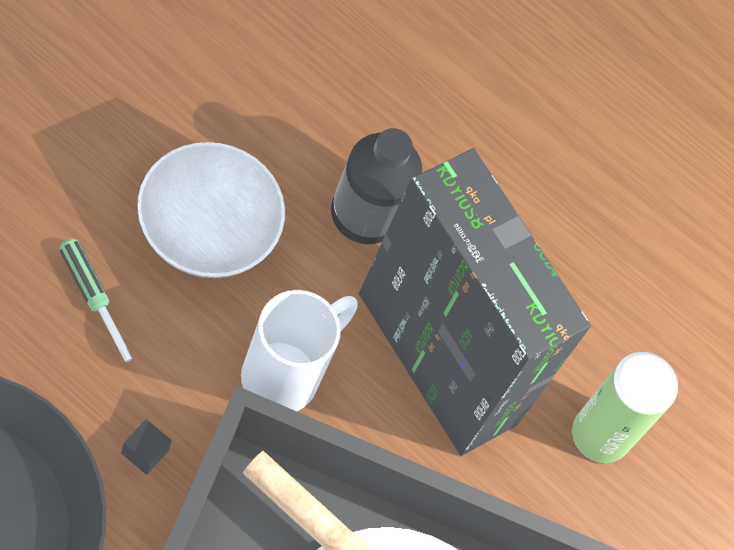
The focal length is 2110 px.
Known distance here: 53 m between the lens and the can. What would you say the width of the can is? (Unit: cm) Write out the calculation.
53 m can't be right, so I'll go by the picture.
Distance from the camera ≈ 170.4 cm
Endpoints: (600, 386), (648, 428)
Apparent span = √((648 − 600)² + (428 − 386)²) = 64 px
Real span = distance from the camera × apparent span / focal length = 170.4 × 64 / 2110 = 5.2 cm
